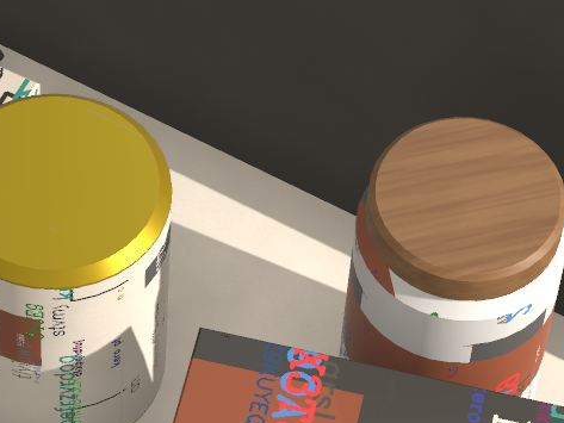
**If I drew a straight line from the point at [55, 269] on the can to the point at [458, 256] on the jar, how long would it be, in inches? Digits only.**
4.9

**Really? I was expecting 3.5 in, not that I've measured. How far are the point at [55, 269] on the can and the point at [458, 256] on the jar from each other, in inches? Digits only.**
4.9

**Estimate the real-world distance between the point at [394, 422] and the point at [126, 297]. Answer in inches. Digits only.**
3.7

